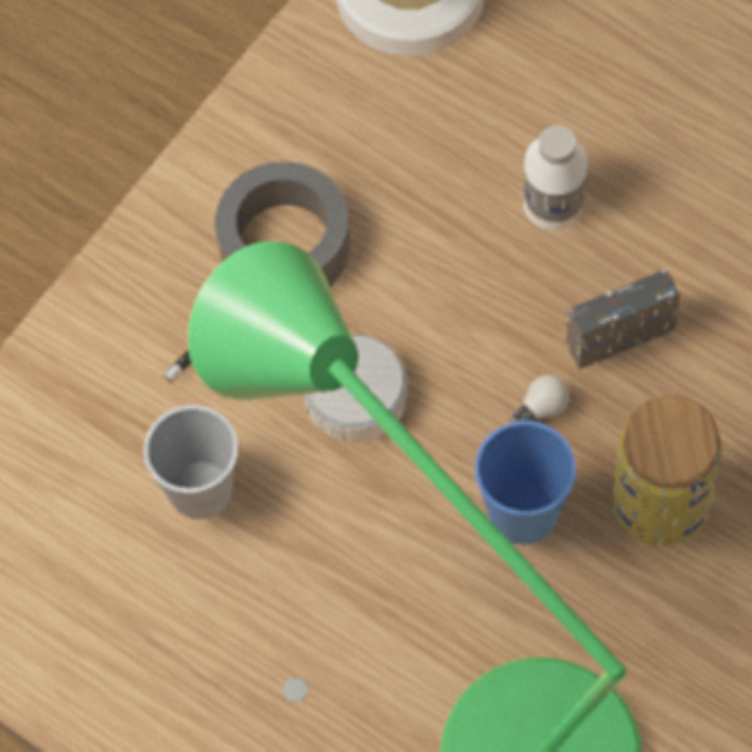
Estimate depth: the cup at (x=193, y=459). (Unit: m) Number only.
2.31
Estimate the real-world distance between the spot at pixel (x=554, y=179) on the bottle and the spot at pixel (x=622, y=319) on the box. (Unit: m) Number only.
0.13
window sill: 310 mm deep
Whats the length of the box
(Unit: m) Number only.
0.1
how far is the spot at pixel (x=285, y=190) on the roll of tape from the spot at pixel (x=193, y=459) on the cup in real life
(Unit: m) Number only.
0.25
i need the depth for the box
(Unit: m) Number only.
2.31
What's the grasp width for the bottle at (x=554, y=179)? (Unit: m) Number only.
0.05
